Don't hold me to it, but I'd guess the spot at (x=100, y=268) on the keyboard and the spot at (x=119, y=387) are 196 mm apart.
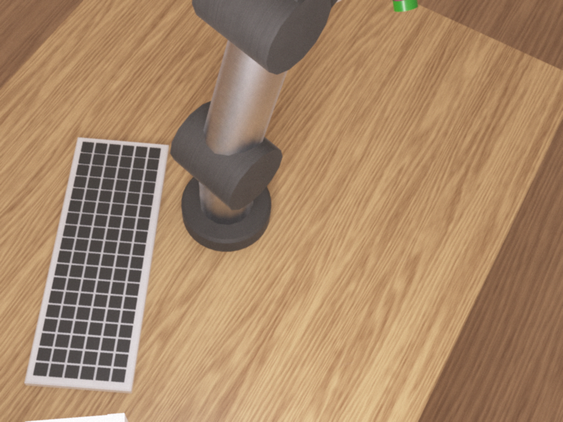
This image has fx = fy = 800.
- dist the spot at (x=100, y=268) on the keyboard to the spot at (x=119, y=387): 161 mm
